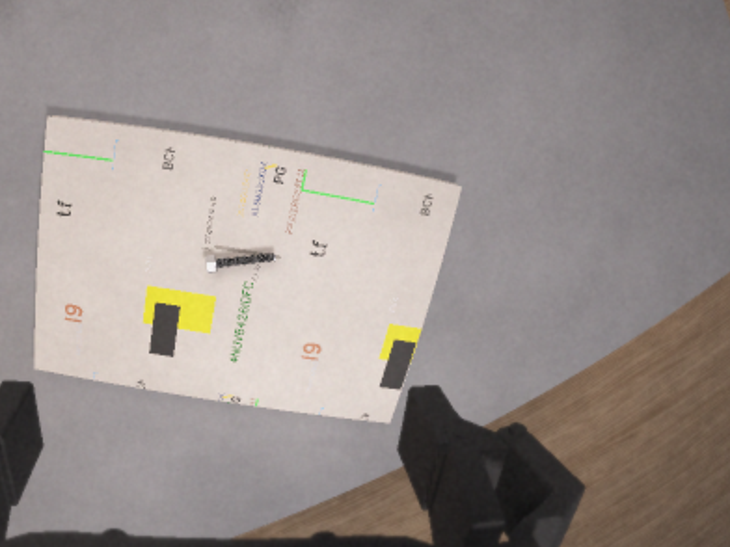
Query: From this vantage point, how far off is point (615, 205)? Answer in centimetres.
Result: 37.3 cm.
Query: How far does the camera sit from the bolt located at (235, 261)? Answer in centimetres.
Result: 31.7 cm.
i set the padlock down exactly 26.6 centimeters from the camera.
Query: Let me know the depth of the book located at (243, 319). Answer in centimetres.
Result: 33.6 cm.
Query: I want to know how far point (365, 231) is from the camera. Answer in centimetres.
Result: 33.3 cm.
